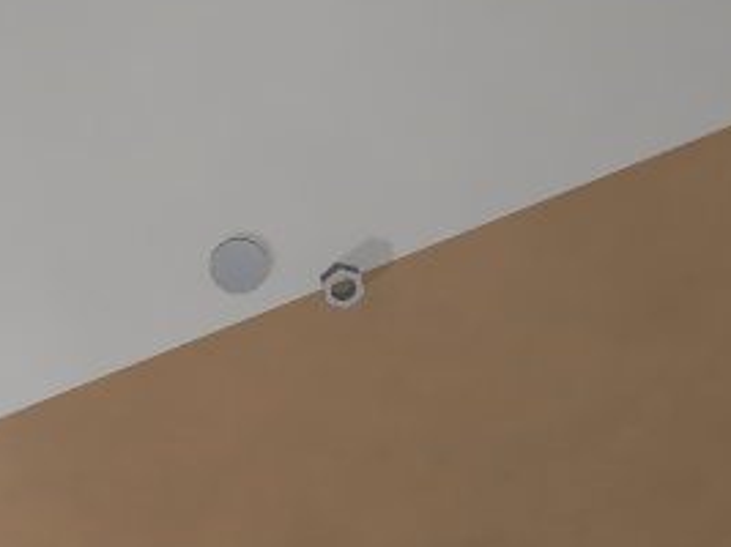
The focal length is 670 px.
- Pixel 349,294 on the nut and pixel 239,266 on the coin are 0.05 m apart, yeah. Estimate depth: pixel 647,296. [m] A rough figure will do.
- Pixel 647,296 is at a depth of 0.34 m.
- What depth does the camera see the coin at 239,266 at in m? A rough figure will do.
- Seen from the camera, the coin at 239,266 lies at a depth of 0.29 m.
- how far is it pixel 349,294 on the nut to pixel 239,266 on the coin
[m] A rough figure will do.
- Measured in 3D, the distance from pixel 349,294 on the nut to pixel 239,266 on the coin is 0.05 m.
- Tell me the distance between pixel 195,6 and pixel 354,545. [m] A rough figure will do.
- A straight line from pixel 195,6 to pixel 354,545 would be 0.28 m long.
